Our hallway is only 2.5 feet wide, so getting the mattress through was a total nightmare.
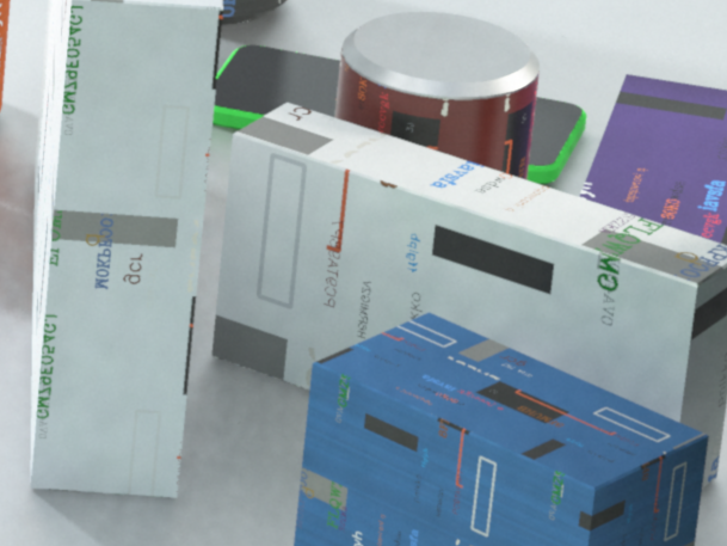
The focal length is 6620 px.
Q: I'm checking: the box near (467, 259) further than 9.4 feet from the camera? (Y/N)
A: N.
